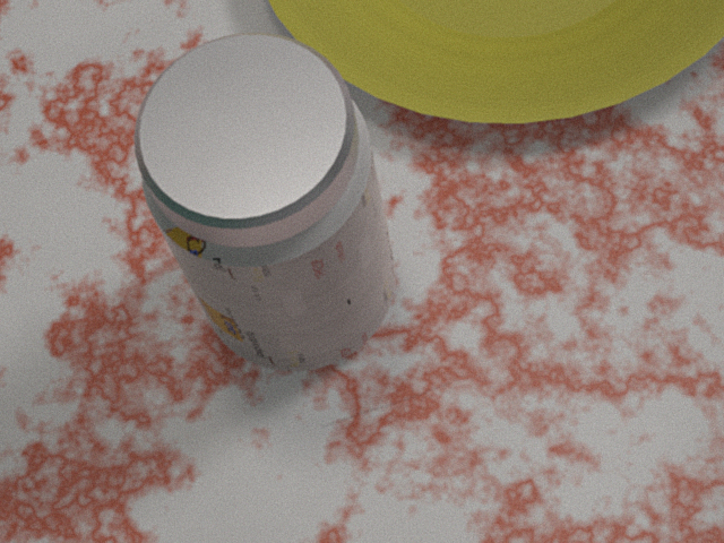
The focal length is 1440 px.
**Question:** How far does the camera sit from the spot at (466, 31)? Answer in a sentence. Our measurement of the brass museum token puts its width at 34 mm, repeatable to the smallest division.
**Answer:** The camera sees the spot at (466, 31) at a depth of 495 mm.

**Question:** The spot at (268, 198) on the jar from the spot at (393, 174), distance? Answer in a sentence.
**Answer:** The direct distance between the spot at (268, 198) on the jar and the spot at (393, 174) works out to 126 mm.

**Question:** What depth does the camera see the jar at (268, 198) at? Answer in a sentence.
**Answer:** The depth of the jar at (268, 198) is 360 mm.

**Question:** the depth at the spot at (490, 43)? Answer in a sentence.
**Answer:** The distance from the camera to the spot at (490, 43) is 490 mm.

